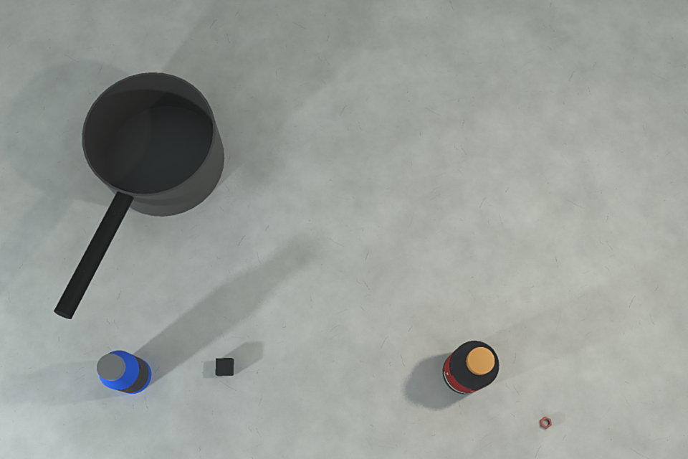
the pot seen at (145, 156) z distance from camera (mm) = 1090
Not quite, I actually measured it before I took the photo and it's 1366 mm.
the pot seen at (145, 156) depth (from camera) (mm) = 1366
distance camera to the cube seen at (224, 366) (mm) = 1246
